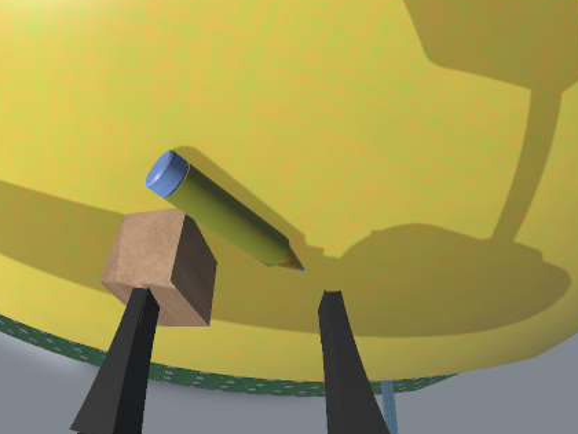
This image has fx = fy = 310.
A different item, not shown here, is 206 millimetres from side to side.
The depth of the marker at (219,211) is 114 millimetres.
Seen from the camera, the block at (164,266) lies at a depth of 111 millimetres.
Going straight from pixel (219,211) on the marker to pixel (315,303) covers 120 millimetres.
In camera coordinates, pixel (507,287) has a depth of 220 millimetres.
